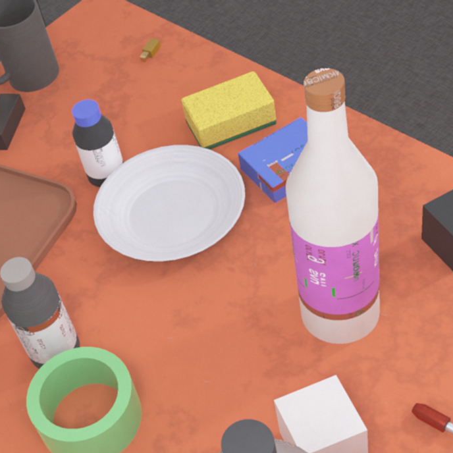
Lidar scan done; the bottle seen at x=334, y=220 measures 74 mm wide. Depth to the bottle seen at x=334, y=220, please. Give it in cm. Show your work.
Physical size ≈ 7.4 cm (given)
Endpoints: (287, 207), (377, 205)
Apparent size = √((377 - 287)² + (207 - 205)²) = 90 px
Focal length ≈ 960 px
Distance from the camera = focal length × physical size / apparent size = 960 × 7.4 / 90 = 78.9 cm
